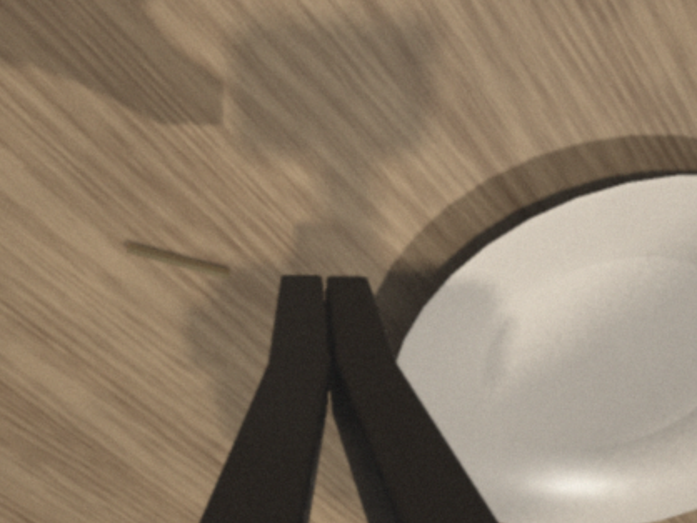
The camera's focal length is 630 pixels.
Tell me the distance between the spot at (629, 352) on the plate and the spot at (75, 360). That's roughly 19cm.
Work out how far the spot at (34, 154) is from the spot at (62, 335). Approximately 6.8cm.
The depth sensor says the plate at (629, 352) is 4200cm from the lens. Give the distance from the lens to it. 4200cm can't be right. It looks like about 22.8cm.
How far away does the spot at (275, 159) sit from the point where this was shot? Around 17.9cm.
